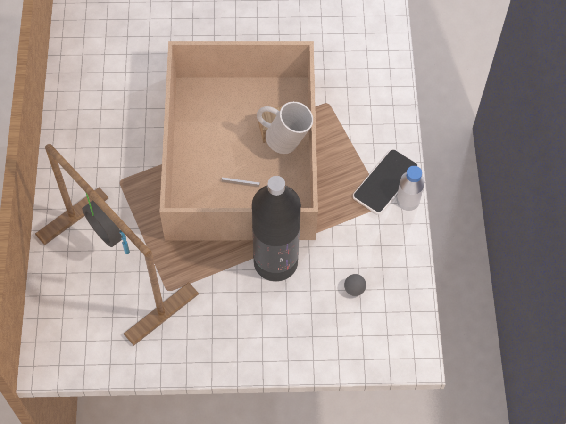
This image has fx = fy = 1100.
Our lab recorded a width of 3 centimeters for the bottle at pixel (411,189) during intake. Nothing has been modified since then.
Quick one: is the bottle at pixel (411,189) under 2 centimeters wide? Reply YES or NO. NO.
